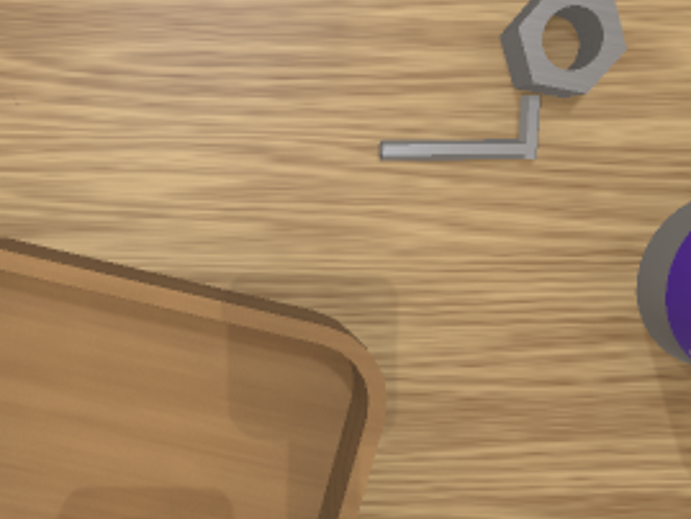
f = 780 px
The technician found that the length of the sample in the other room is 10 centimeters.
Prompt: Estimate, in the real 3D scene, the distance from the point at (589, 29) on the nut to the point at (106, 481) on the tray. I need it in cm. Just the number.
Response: 18.5

